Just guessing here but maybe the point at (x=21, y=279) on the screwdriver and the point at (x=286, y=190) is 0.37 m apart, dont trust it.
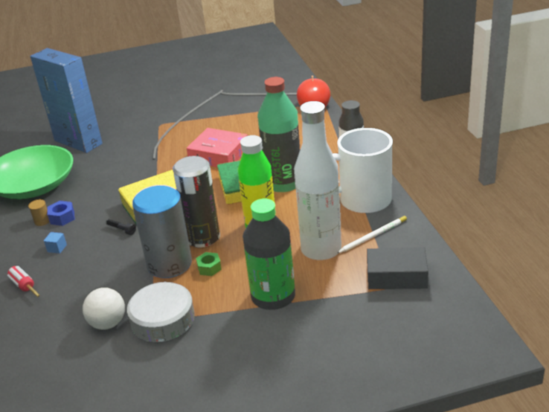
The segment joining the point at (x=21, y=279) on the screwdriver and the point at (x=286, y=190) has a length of 0.433 m.
